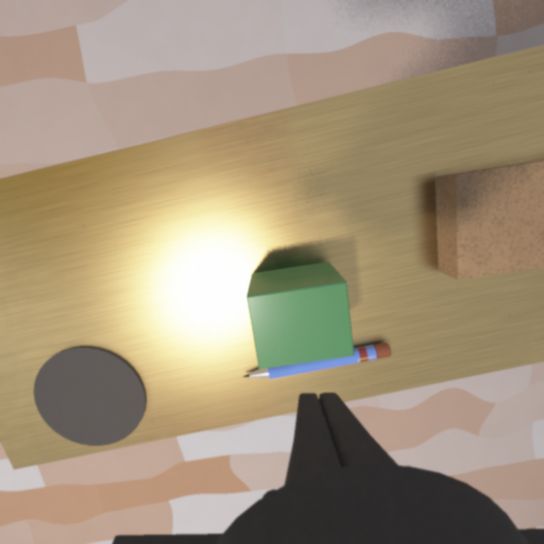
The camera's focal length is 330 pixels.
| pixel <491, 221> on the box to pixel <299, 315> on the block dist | 0.16 meters |
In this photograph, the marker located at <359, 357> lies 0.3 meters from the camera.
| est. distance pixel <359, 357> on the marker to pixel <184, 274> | 0.18 meters |
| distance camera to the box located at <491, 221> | 0.25 meters |
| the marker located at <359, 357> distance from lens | 0.3 meters |
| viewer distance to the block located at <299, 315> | 0.23 meters |
